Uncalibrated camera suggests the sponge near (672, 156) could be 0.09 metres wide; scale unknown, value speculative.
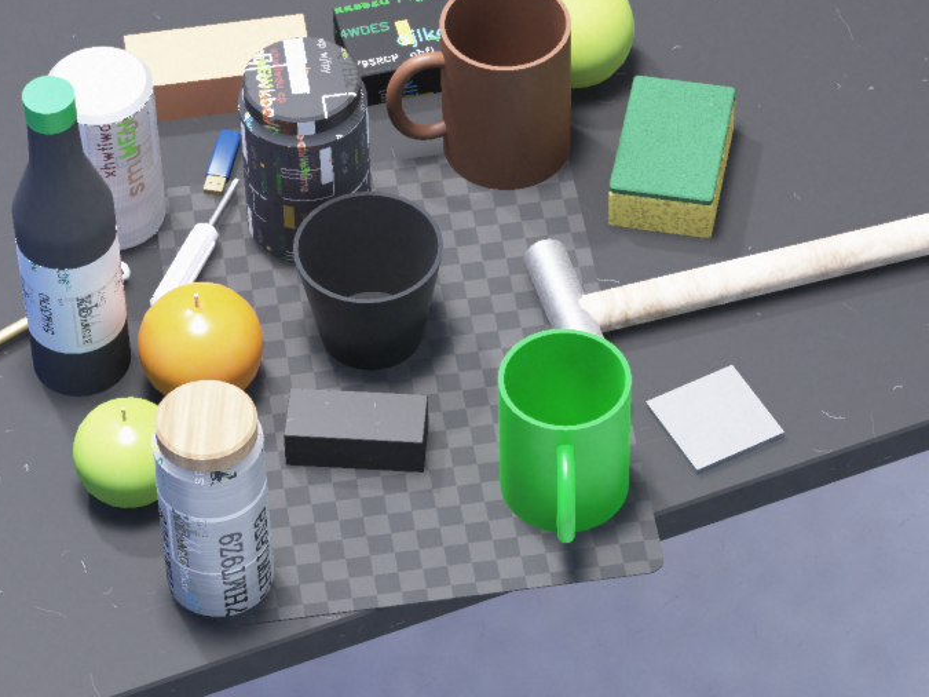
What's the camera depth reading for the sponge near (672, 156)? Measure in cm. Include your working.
Actual span ≈ 6.6 cm
Edge pixels: (618, 145), (724, 166)
Apparent span = √((724 - 618)² + (166 - 145)²) = 108 px
Focal length ≈ 4120 px
Distance = focal length × actual span / apparent span = 4120 × 6.6 / 108 = 251.8 cm
